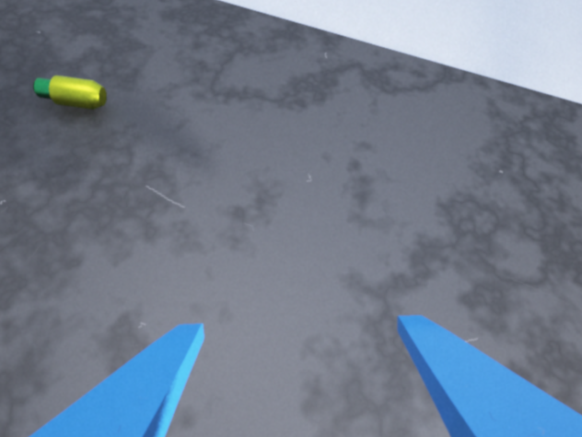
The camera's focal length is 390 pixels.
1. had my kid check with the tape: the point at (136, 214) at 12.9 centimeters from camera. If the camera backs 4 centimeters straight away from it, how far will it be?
16.9 centimeters
